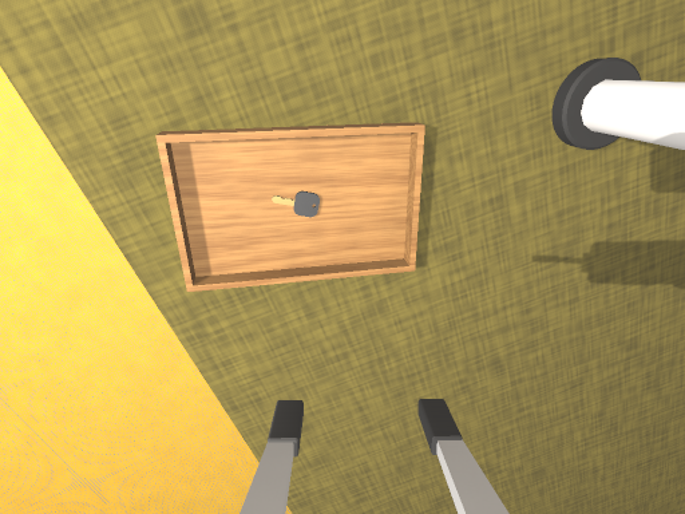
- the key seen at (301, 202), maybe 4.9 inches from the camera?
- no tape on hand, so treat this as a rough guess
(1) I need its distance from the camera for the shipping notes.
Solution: Roughly 16.6 inches.
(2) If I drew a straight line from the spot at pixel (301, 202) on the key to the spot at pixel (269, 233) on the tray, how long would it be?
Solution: Roughly 1.9 inches.
